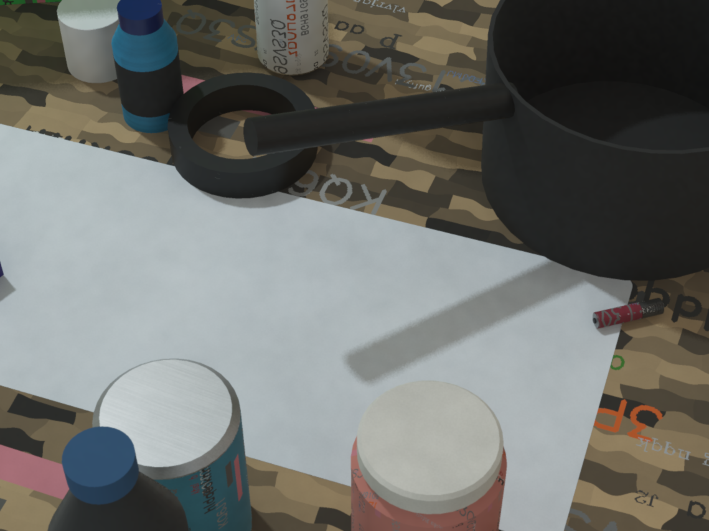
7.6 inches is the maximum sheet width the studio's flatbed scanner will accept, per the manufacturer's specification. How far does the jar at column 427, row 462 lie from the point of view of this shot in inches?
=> 26.1
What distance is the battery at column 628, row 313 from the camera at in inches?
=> 34.8
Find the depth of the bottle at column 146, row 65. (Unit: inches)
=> 37.9
